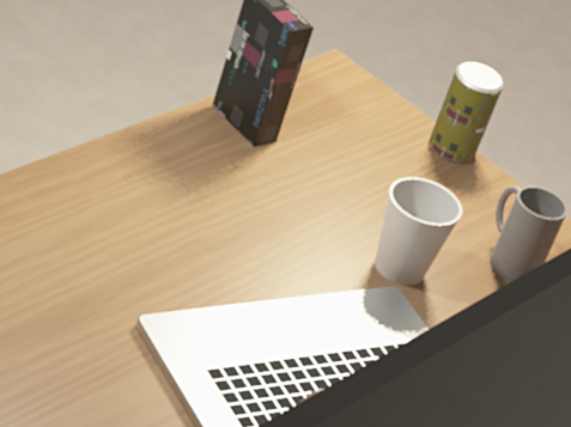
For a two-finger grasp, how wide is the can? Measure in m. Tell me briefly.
Approximately 0.06 metres.
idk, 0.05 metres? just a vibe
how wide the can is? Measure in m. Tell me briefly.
0.06 metres wide.
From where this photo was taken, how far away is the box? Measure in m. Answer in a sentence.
The box sits about 2.44 metres away.
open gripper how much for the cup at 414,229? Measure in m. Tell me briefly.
Roughly 0.08 metres.
